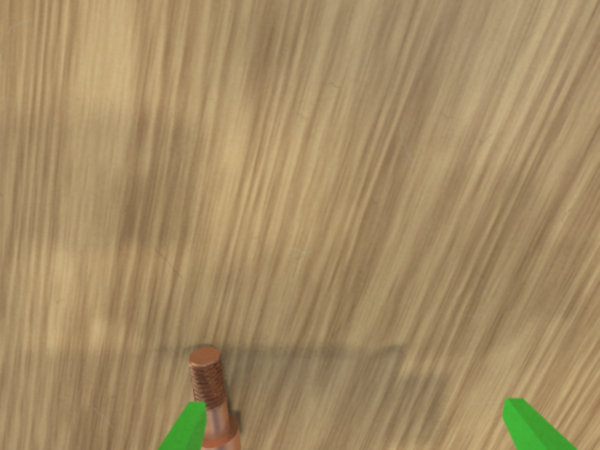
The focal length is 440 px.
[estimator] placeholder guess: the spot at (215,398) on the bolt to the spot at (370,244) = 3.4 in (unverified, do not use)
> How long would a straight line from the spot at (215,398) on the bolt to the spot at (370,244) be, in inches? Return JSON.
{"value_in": 2.7}
